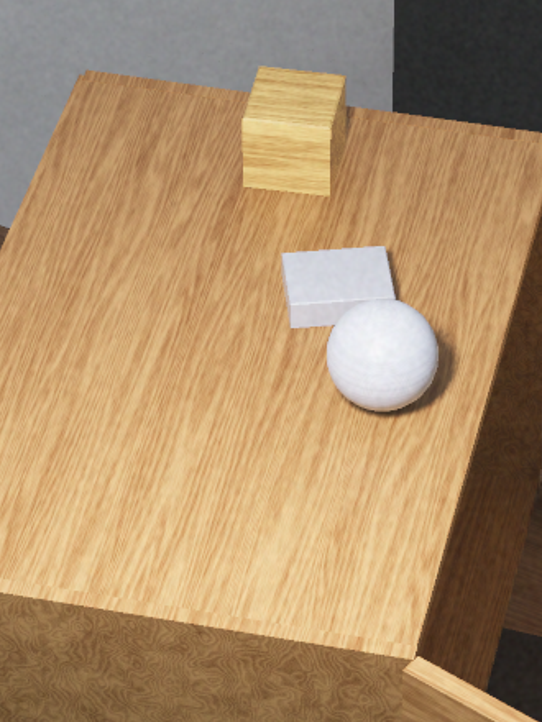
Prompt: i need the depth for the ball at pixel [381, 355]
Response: 2.09 metres

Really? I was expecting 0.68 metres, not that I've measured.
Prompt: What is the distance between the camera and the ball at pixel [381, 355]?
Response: 2.09 metres

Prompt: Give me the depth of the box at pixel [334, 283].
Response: 2.19 metres

